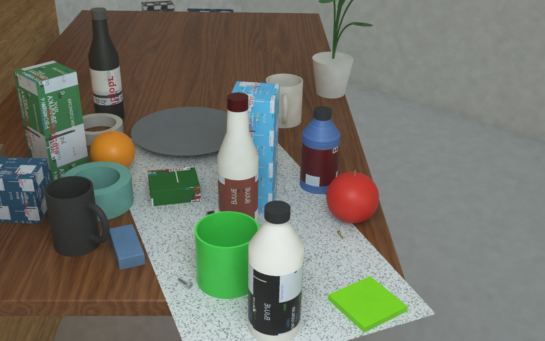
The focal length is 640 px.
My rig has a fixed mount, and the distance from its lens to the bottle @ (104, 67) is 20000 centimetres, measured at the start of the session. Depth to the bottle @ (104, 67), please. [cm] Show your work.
20000 centimetres can't be right, so I'll go by the picture.
Physical size ≈ 21.6 cm
Edges: (98, 7), (109, 113)
Apparent size = √((109 - 98)² + (113 - 7)²) = 107 px
Depth = focal length · physical size / apparent size = 640 · 21.6 / 107 = 129.2 cm
